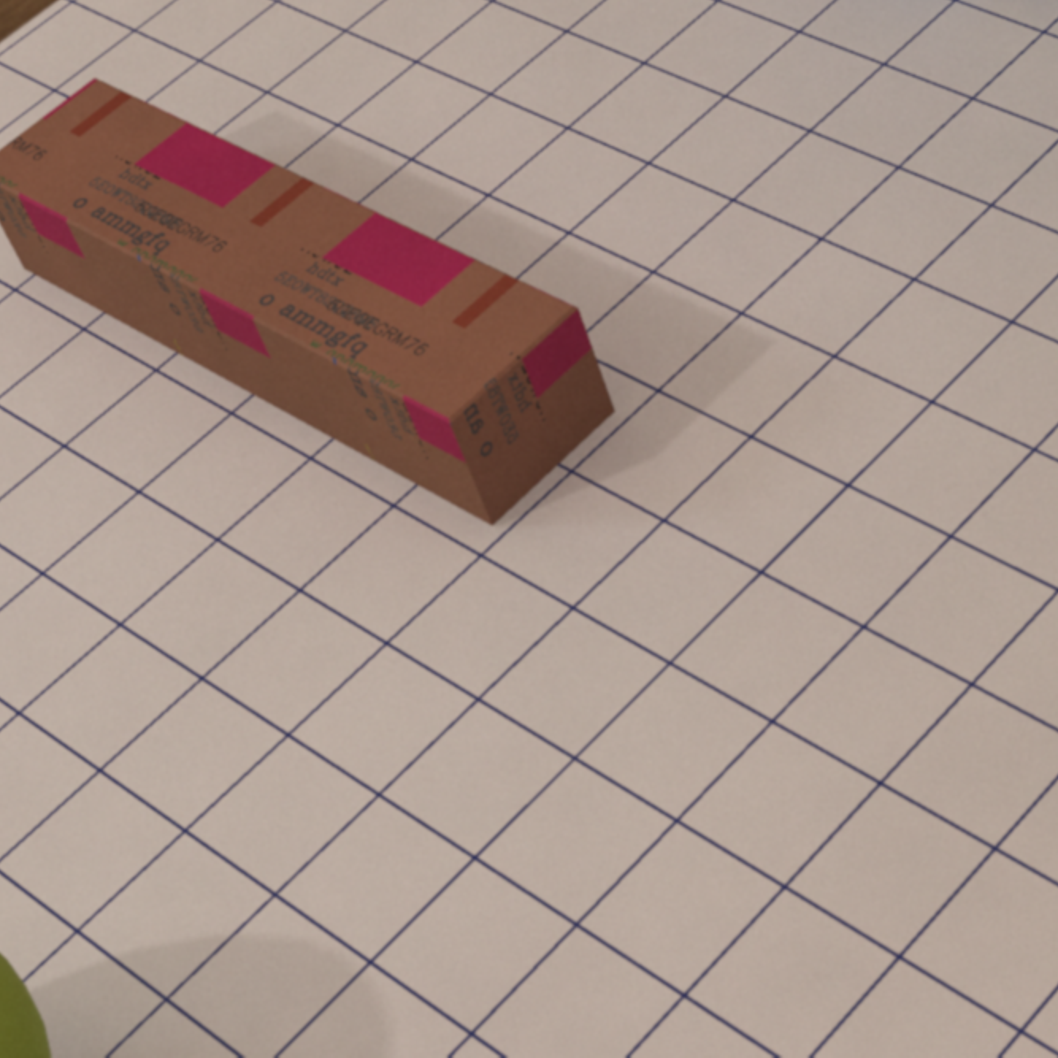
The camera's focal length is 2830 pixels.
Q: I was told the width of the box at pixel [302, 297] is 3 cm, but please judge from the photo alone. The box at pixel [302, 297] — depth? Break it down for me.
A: Physical span ≈ 5.6 cm
Edges: (241, 386), (345, 197)
Apparent span = √((345 − 241)² + (386 − 197)²) = 216 px
Distance from the camera = focal length × physical span / apparent span = 2830 × 5.6 / 216 = 73.4 cm
